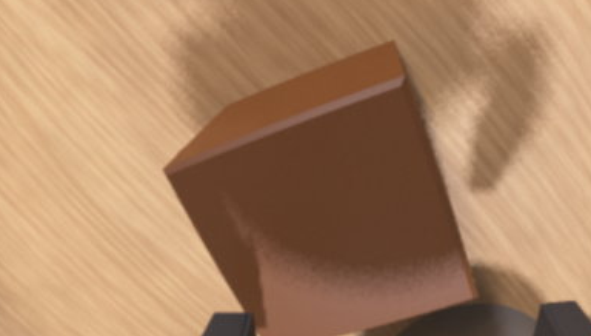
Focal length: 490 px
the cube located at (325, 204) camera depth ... 10.6 centimeters
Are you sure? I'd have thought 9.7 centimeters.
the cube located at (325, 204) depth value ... 10.6 centimeters
